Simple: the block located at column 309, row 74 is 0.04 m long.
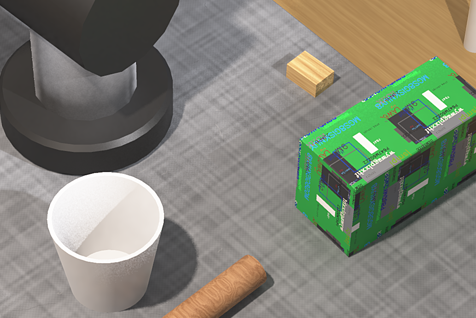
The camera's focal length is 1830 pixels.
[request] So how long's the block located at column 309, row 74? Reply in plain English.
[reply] Using the given value, 0.04 m.
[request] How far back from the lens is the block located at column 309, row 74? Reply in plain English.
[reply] Depth: 1.6 m.
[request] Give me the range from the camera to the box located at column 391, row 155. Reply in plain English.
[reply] Depth: 1.45 m.
